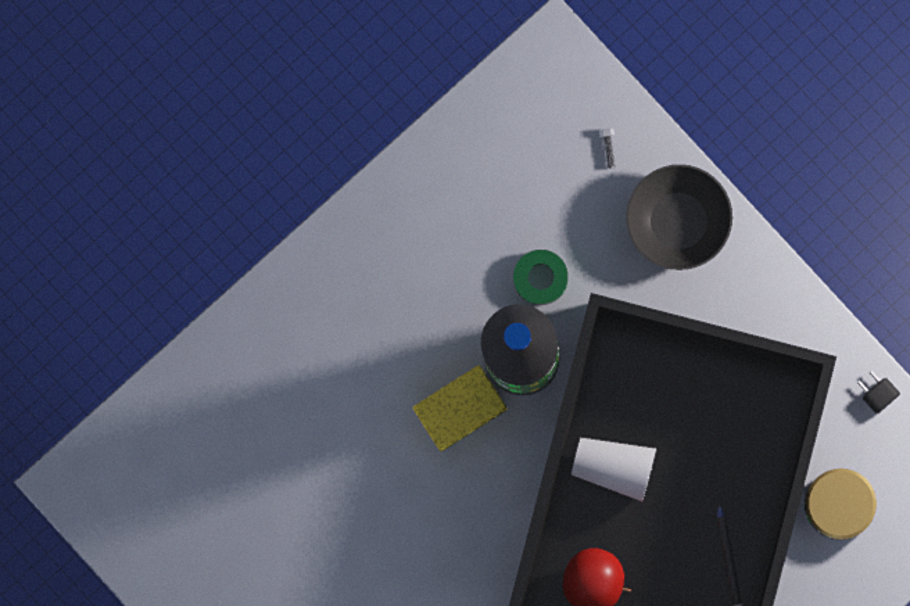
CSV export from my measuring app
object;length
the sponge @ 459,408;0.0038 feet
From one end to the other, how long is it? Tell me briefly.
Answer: It looks closer to 0.3 feet, so I'd double-check that 0.0038 feet.
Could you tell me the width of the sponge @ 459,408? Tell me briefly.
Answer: Looks like 0.2 feet.
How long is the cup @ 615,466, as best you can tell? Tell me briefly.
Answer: I make the cup @ 615,466 about 0.3 feet.
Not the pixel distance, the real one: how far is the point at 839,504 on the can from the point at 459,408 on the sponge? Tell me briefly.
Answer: I'd say 1.5 feet.
